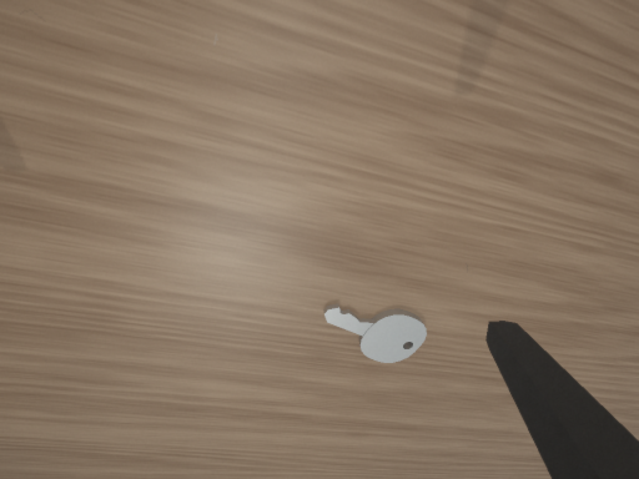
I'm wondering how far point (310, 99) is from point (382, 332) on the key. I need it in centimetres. 8.5 centimeters.
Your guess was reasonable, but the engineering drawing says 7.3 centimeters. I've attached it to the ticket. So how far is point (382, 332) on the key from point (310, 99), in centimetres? 7.3 centimeters.
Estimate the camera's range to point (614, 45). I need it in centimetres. 9.2 centimeters.
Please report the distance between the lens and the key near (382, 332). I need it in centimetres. 12.7 centimeters.
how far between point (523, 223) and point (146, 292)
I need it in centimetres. 10.4 centimeters.
